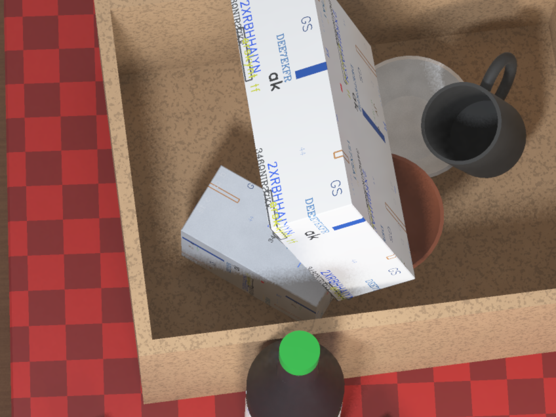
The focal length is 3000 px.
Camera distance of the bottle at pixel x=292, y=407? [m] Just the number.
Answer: 2.27
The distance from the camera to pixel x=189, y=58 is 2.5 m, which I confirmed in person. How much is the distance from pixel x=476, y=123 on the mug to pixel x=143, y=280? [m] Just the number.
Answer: 0.34
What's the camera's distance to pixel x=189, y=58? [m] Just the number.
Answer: 2.5
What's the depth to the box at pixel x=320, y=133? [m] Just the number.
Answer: 2.22
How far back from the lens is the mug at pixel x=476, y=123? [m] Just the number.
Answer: 2.46
